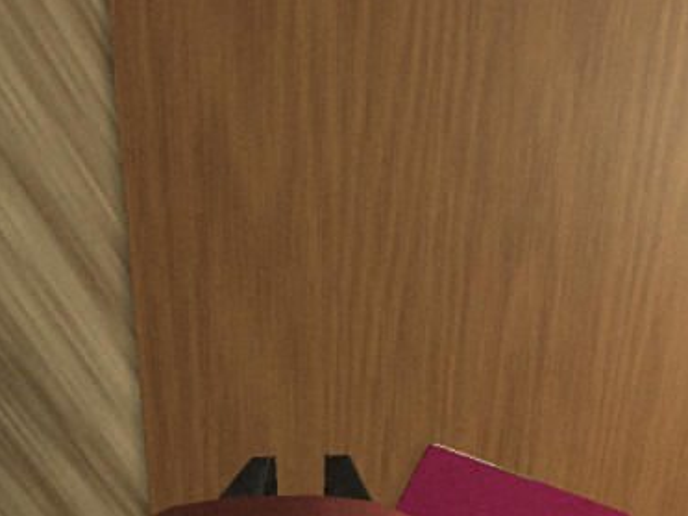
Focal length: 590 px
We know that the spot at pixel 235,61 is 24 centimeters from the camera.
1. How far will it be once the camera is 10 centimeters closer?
14 centimeters
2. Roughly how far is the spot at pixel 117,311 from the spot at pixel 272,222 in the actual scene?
8.3 centimeters
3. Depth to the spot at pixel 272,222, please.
25.7 centimeters
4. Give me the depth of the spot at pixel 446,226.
26 centimeters
